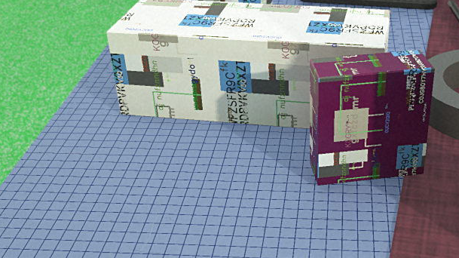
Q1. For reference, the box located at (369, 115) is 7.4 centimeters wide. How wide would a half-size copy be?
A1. 3.7 centimeters.

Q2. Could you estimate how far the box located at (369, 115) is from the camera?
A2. 40.2 centimeters.

